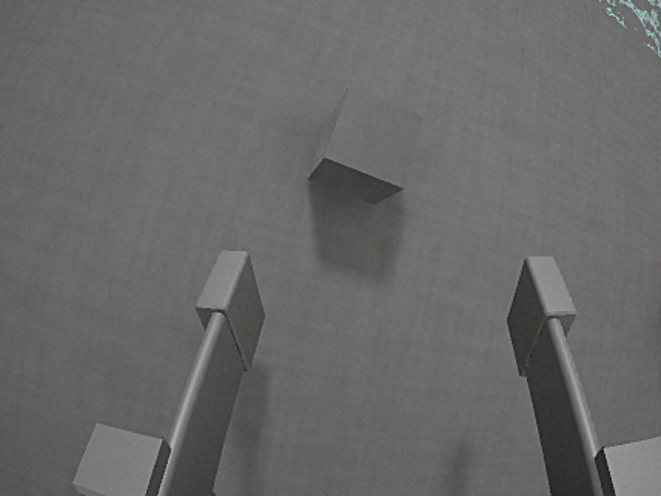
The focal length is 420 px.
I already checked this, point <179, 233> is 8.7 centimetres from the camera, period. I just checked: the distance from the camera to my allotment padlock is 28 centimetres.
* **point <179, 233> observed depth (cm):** 8.7
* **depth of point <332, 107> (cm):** 9.8
